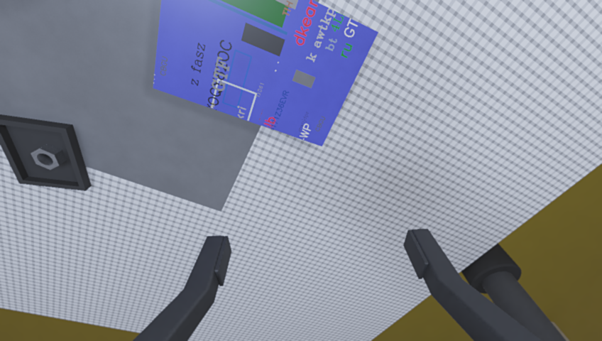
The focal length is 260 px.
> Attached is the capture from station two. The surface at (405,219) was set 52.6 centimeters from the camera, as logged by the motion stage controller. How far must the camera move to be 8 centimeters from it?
44.6 centimeters
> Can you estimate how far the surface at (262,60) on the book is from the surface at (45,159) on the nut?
38.2 centimeters
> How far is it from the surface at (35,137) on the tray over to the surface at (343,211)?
52.2 centimeters
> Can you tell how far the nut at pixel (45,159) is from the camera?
40.4 centimeters
